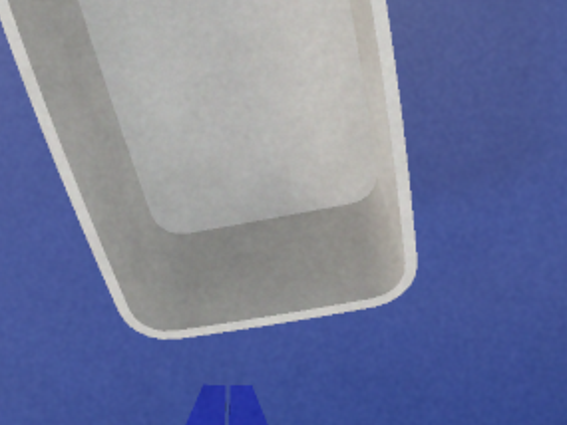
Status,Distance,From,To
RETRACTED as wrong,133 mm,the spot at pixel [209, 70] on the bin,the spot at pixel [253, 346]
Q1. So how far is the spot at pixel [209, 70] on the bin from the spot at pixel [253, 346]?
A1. 186 mm

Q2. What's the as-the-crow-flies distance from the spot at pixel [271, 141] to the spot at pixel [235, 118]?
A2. 22 mm

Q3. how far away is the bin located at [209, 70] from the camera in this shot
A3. 305 mm

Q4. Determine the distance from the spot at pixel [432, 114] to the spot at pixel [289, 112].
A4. 73 mm

